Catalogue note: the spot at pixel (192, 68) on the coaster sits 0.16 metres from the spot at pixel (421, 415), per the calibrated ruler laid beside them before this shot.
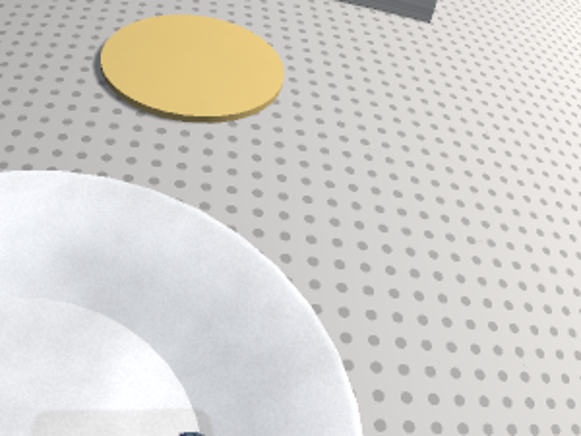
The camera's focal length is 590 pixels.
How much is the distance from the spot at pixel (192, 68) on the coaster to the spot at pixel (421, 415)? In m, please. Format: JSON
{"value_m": 0.16}

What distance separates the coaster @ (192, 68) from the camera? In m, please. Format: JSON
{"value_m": 0.238}

